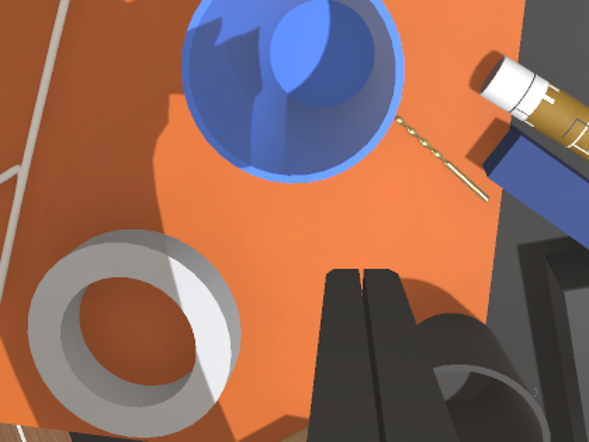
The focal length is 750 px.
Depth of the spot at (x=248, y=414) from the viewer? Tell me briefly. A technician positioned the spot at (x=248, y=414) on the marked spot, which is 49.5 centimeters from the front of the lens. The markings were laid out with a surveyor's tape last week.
49.5 centimeters, going by the figure you gave.
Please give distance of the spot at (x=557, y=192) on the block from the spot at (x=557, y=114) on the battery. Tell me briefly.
Straight line: 4 centimeters.
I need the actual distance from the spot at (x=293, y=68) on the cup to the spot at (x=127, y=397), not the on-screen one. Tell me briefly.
Straight line: 23.5 centimeters.
